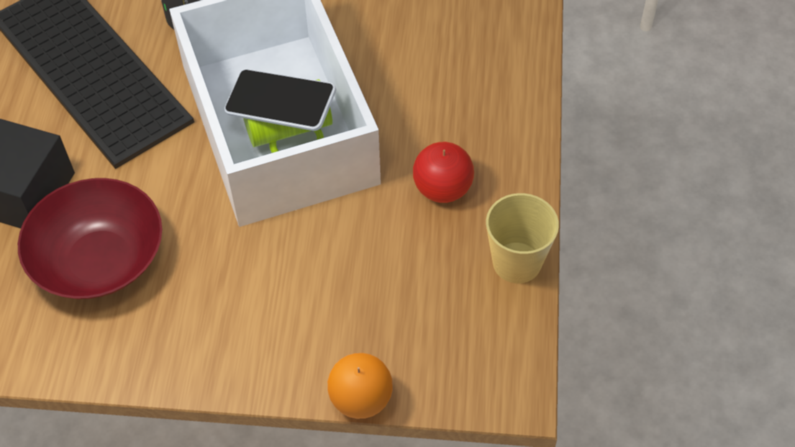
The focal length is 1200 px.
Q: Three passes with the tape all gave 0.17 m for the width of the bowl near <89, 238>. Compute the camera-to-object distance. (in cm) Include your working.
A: Physical size = 17.0 cm (your figure)
Edges: (19, 262), (160, 215)
Size in pixels = sqrt((160 - 19)^2 + (262 - 215)^2) = 149 px
Distance = focal length * physical size / size in pixels = 1200 * 17.0 / 149 = 136.9 cm
